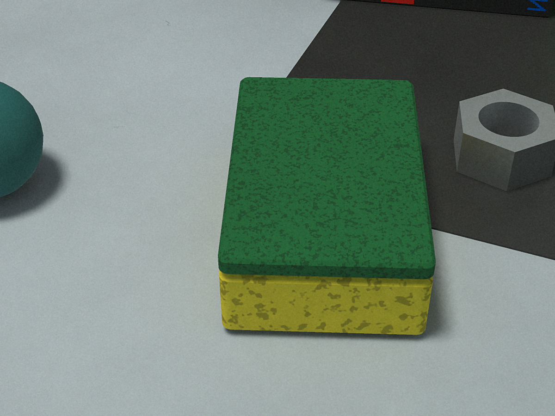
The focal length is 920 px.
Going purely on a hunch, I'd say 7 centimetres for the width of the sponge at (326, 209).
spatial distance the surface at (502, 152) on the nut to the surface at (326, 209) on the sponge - 8 centimetres.
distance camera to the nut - 30 centimetres.
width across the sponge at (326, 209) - 6 centimetres.
